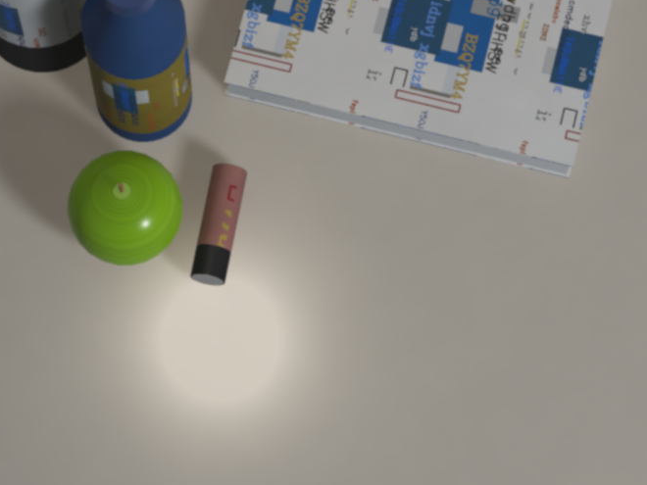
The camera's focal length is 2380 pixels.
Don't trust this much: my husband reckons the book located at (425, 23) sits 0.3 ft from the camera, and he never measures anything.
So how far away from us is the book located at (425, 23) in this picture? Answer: 4.7 ft.
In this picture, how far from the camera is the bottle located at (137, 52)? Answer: 4.3 ft.
